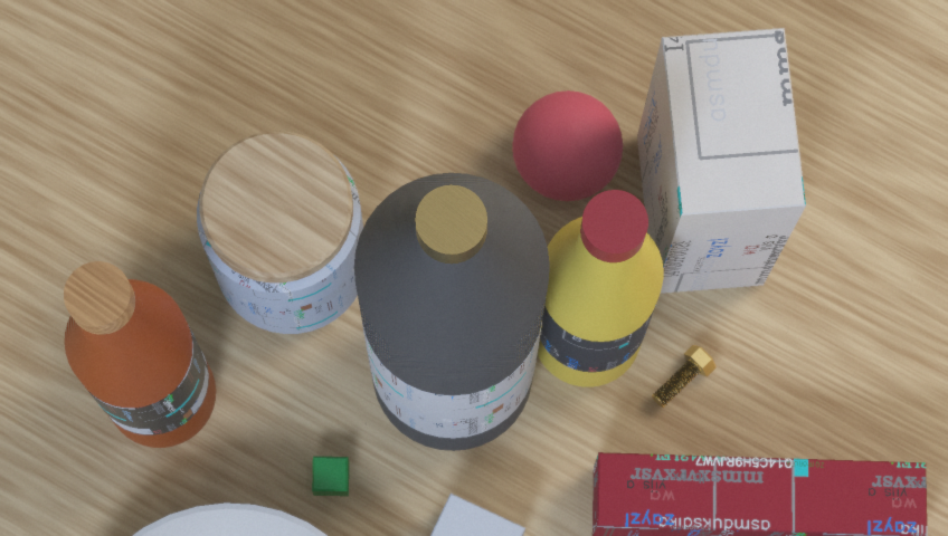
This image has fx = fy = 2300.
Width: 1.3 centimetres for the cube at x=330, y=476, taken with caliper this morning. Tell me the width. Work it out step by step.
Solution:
True size ~ 1.3 cm (your figure)
There's nothing to calculate: the width is 1.3 cm.
